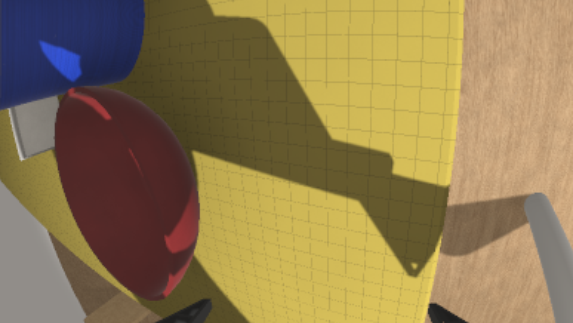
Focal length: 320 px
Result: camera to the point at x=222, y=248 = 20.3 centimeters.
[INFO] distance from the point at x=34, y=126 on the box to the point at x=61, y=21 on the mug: 18.6 centimeters.
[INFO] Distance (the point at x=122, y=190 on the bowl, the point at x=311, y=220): 15.2 centimeters.
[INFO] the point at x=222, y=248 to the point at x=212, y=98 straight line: 9.5 centimeters.
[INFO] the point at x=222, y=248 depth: 20.3 centimeters.
